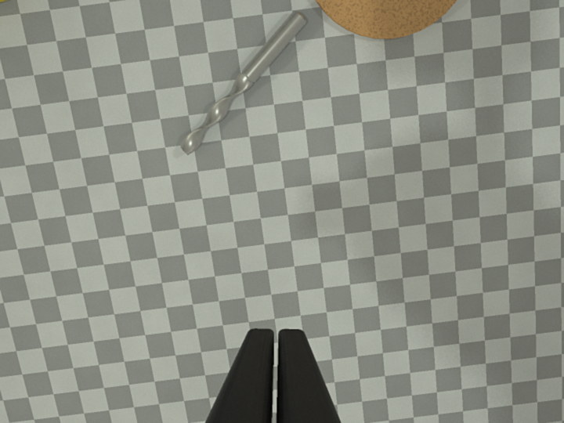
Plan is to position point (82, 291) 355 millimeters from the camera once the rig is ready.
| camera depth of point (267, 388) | 90 millimeters |
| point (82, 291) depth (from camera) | 329 millimeters |
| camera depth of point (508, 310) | 338 millimeters |
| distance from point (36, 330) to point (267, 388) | 287 millimeters |
